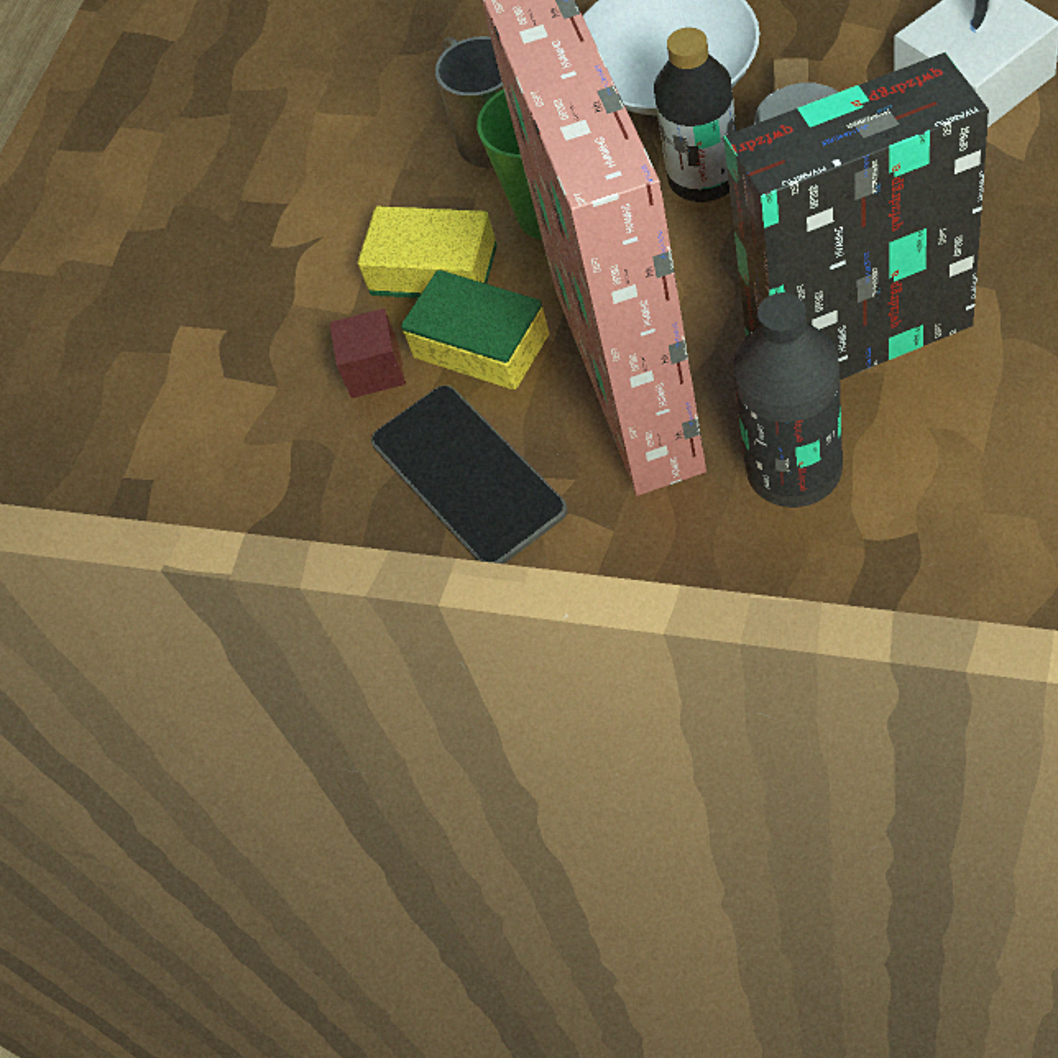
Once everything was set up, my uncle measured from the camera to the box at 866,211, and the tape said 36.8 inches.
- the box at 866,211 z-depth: 36.8 inches
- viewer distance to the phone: 40.7 inches
